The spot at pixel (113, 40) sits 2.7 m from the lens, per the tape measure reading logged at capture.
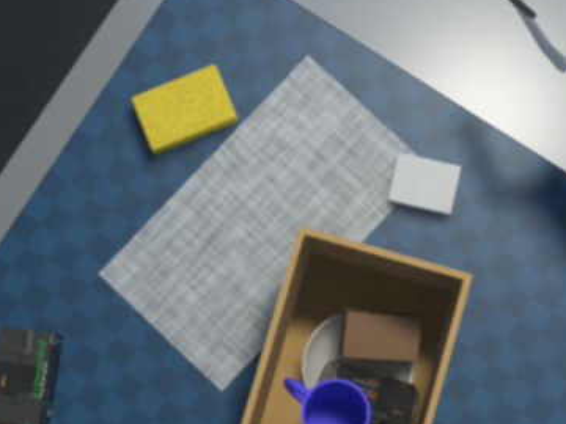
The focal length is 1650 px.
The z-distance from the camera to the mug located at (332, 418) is 1.87 m.
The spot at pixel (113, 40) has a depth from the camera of 2.7 m.
